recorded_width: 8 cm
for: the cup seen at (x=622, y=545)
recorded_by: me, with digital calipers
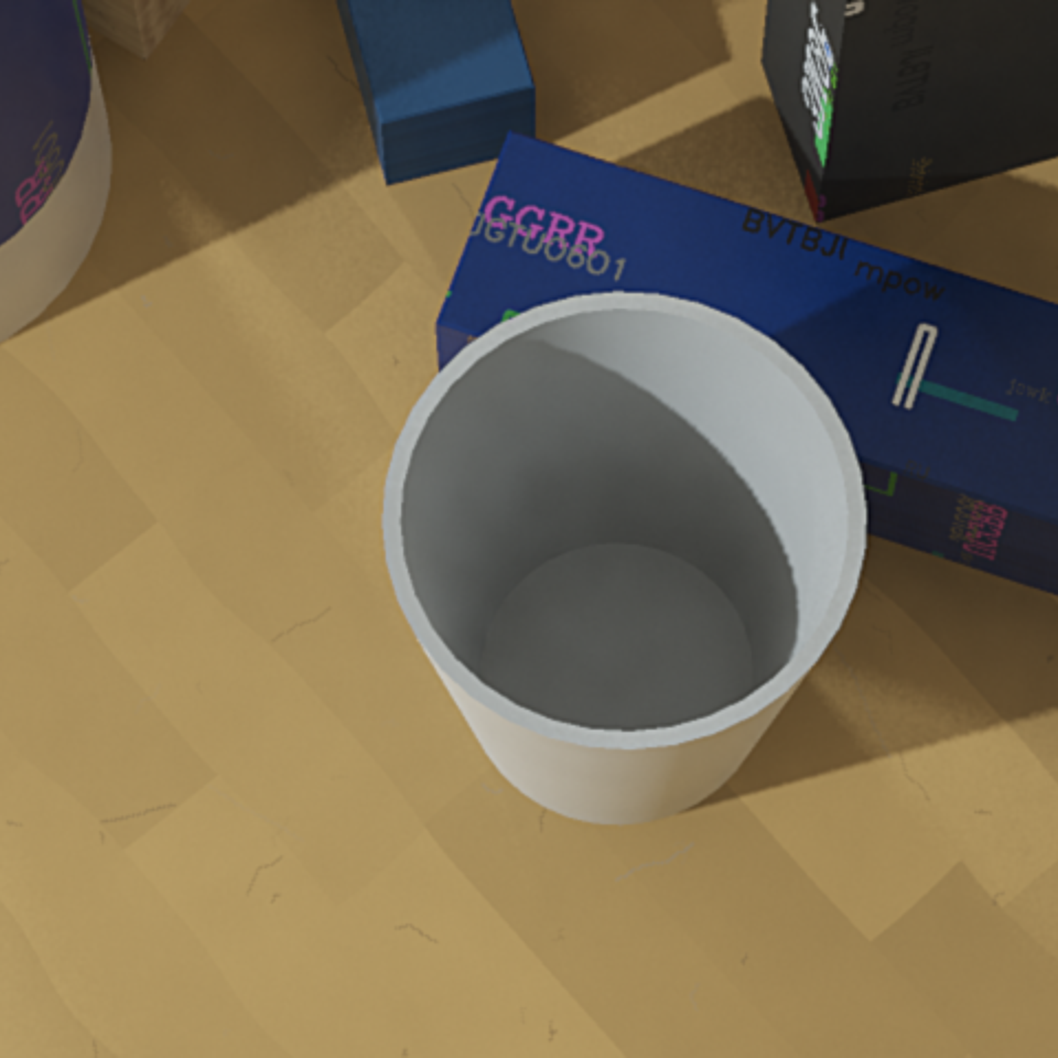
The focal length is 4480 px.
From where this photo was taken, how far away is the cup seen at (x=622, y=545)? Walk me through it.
True size = 8.0 cm (given)
Opposite edges: (419, 399), (801, 679)
Apparent size = sqrt((801 - 419)**2 + (679 - 399)**2) = 474 px
Depth = focal length * true size / apparent size = 4480 * 8.0 / 474 = 75.6 cm
